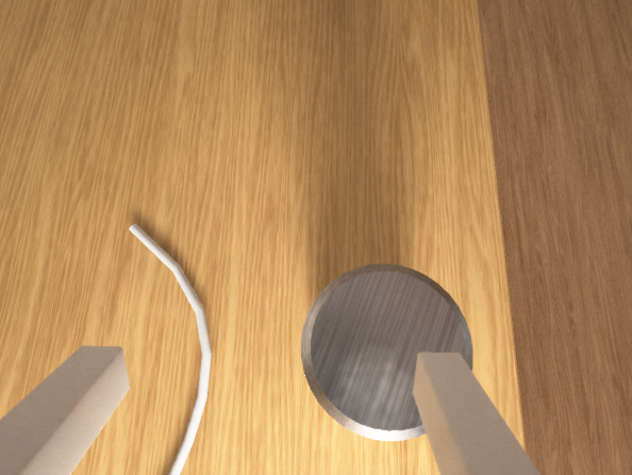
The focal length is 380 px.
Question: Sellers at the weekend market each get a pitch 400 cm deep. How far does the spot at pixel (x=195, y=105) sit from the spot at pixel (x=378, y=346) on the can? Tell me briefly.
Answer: Looks like 26.7 cm.

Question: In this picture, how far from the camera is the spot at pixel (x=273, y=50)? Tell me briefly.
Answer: 33.5 cm from the camera.

